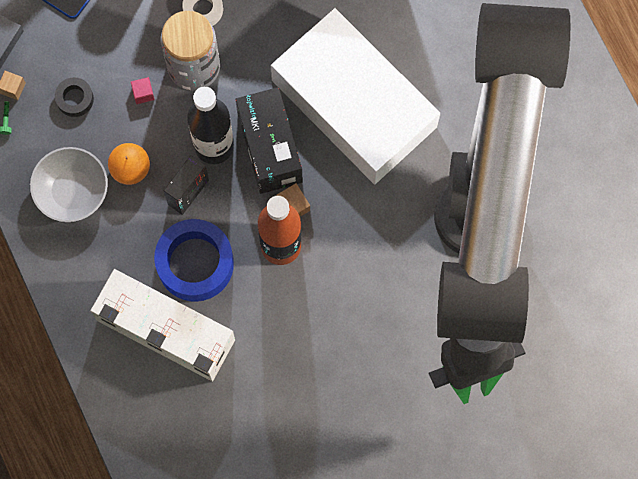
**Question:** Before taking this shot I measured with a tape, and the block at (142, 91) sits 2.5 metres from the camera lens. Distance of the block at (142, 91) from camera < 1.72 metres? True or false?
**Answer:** False

